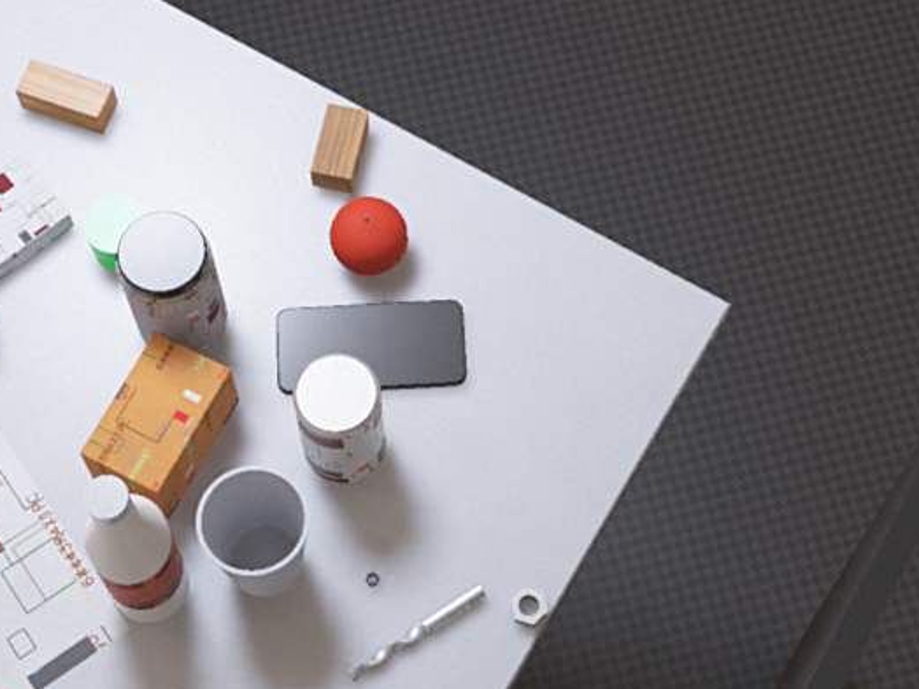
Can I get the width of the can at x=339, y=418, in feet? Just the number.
0.2
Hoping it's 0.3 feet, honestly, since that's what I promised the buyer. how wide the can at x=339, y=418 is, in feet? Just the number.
0.2
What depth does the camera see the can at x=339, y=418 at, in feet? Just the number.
5.2
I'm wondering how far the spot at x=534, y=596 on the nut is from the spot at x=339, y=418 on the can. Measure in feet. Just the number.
0.7
